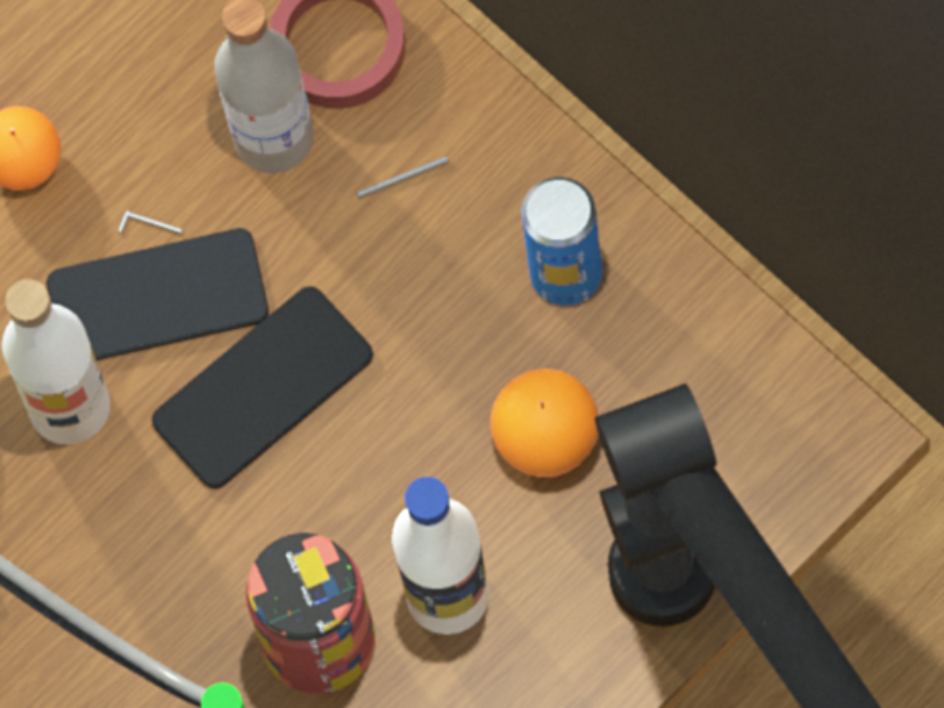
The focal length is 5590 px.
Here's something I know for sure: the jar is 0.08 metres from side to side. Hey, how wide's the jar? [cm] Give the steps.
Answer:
Physical size = 8.0 cm (given)
No estimate is needed, so the answer is 8.0 cm.
